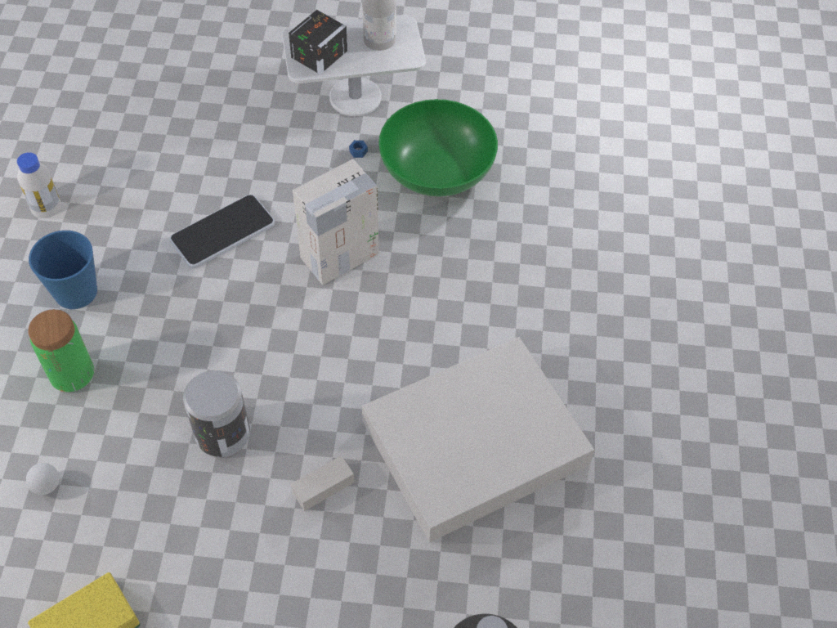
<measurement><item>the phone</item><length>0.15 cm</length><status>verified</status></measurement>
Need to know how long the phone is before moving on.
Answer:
I think there's been a mix-up: it looks like 0.15 m, not 0.15 cm.
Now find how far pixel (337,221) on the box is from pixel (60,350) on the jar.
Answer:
About 0.41 m
